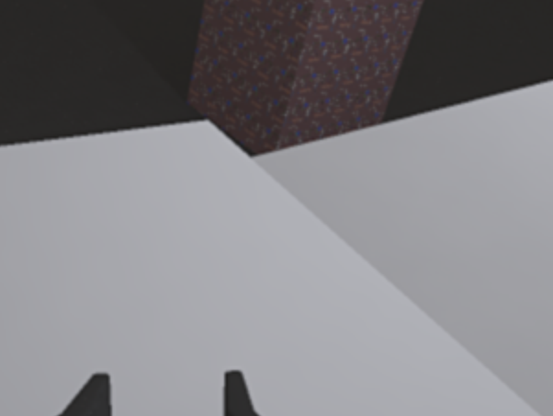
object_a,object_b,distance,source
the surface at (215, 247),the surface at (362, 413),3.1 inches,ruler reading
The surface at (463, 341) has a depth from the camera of 9.4 inches.
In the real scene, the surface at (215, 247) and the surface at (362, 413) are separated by 3.1 inches, point to point.
